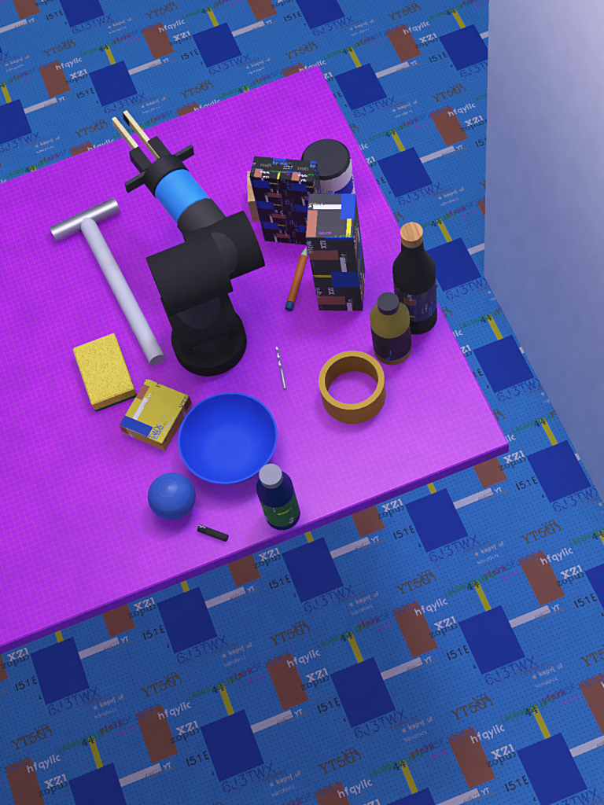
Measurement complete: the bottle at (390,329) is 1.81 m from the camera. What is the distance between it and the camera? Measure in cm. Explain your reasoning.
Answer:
Distance from the camera ≈ 181.0 cm (given)
Answer: 181.0 cm
